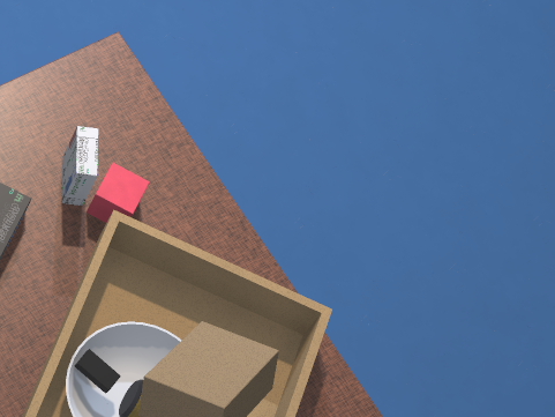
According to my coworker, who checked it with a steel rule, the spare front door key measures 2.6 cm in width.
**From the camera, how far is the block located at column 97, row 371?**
235 cm

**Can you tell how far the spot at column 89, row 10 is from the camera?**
375 cm

